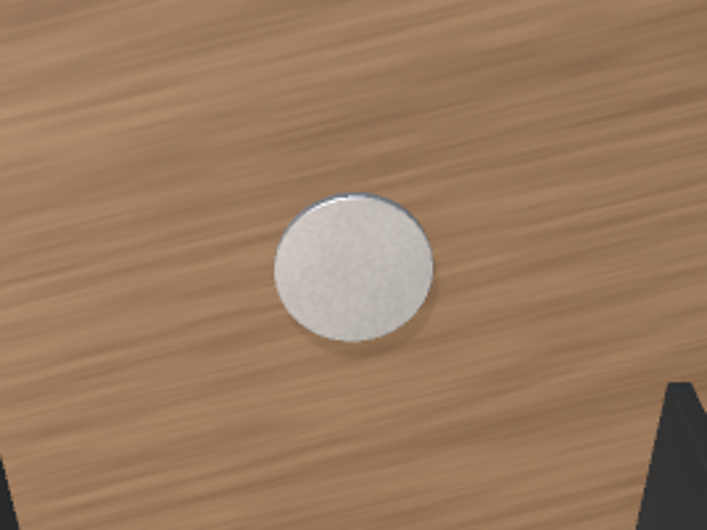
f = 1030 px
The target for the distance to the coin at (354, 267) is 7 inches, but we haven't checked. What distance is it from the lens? 5.1 inches
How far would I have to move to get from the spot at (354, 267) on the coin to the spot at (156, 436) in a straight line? 1.4 inches
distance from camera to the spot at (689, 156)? 5 inches
